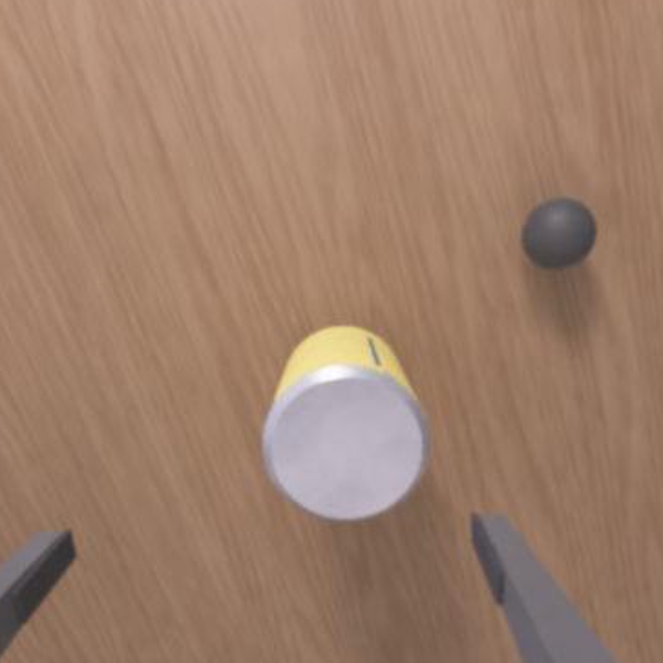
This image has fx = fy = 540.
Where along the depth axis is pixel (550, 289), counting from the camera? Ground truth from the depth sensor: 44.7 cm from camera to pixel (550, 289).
44.7 cm
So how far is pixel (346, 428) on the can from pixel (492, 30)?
31.9 cm
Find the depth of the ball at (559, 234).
38.7 cm
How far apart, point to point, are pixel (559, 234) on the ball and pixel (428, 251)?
10.1 cm
